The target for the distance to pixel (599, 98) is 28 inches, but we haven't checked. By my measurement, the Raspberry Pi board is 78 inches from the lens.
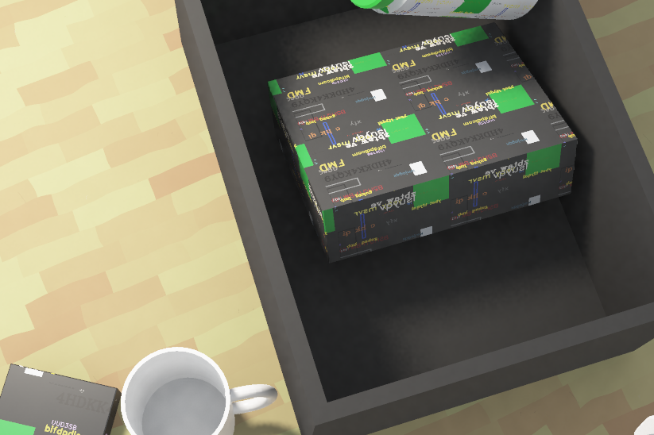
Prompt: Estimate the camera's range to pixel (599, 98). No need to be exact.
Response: About 33 inches.

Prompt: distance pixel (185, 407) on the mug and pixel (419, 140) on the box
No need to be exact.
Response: About 12 inches.

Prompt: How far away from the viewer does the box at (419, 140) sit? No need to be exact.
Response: About 34 inches.

